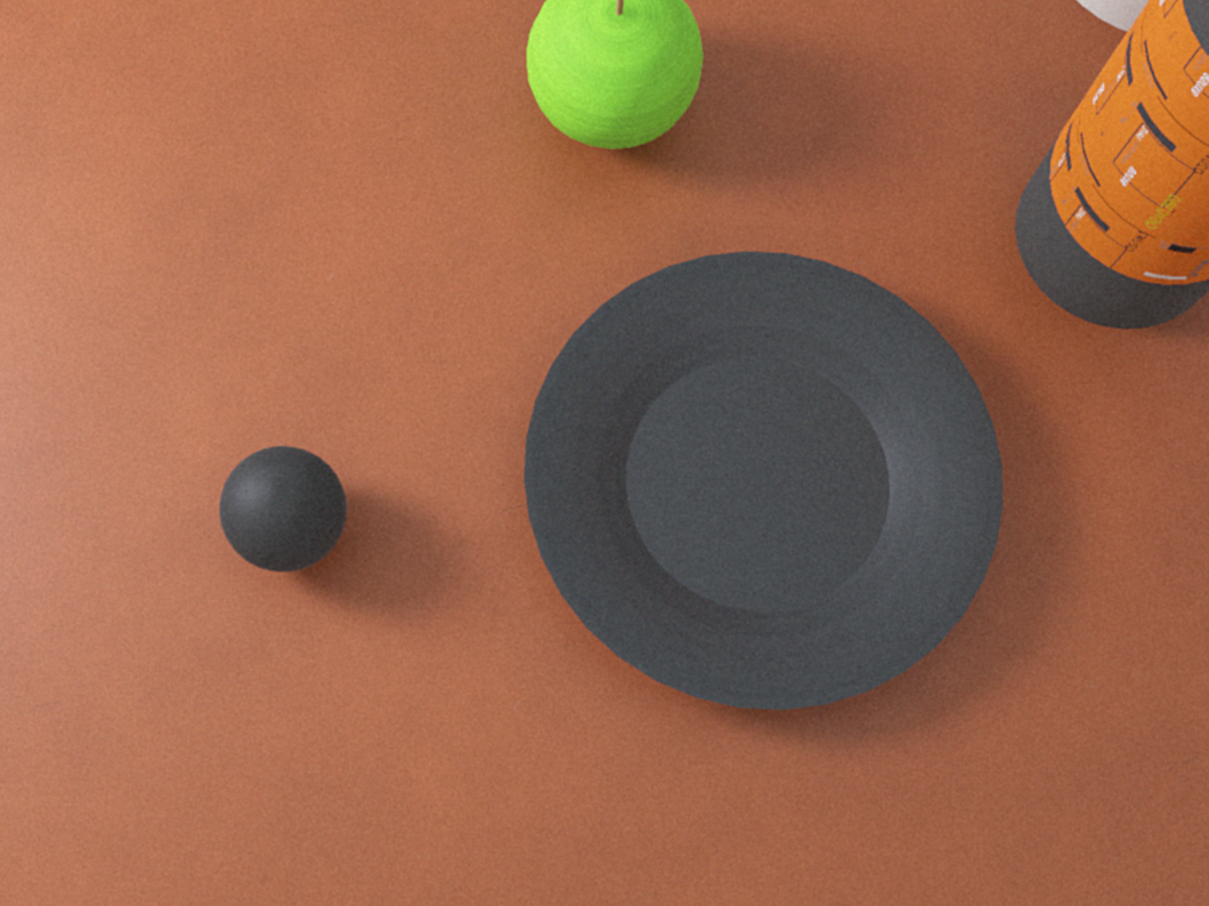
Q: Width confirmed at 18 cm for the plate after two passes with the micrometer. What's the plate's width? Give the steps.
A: Real size = 18.0 cm, as given
So the width is 18.0 cm.
